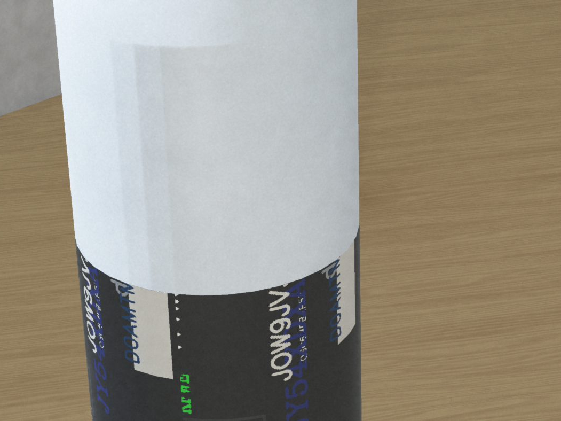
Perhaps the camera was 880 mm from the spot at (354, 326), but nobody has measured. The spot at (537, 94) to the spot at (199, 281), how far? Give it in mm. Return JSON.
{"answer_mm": 3972}
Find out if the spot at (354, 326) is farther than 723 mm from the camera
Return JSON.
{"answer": false}
